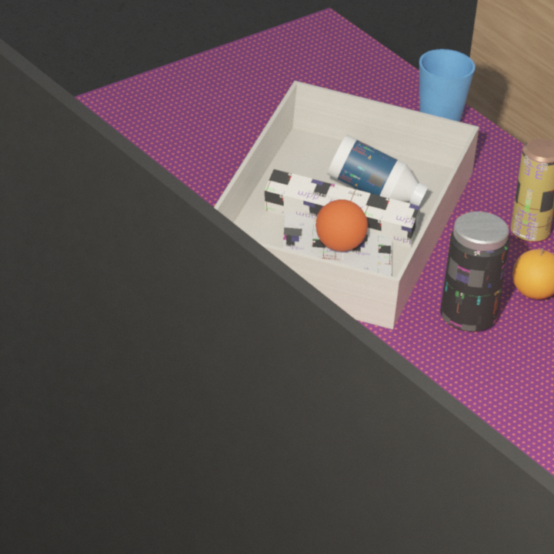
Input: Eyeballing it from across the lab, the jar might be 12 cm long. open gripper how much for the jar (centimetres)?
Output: approximately 7 cm
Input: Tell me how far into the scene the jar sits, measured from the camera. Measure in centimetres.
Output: approximately 356 cm
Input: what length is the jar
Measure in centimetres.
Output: approximately 15 cm
